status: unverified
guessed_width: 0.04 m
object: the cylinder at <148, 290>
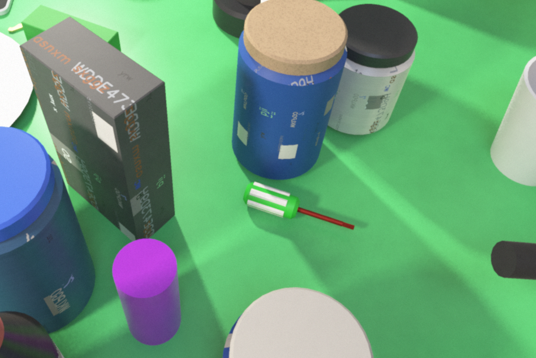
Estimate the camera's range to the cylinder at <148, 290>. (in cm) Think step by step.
Actual size ≈ 3.9 cm
Endpoints: (118, 294), (178, 289)
Size in the image = √((178 - 118)² + (294 - 289)²) = 60 px
Focal length ≈ 540 px
Distance = focal length · actual size / size in the image = 540 · 3.9 / 60 = 35.1 cm
